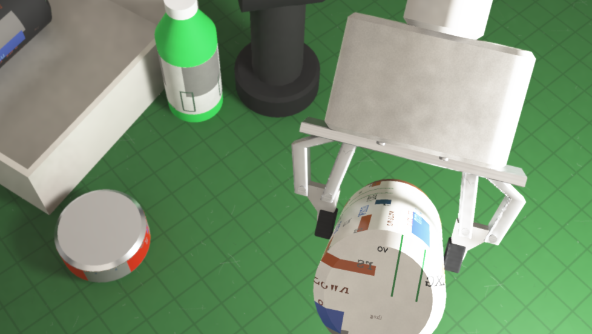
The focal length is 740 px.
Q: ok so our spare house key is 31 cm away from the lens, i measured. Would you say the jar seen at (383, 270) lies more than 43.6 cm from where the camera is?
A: No.
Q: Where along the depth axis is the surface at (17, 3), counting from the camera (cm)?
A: Roughly 78.5 cm.
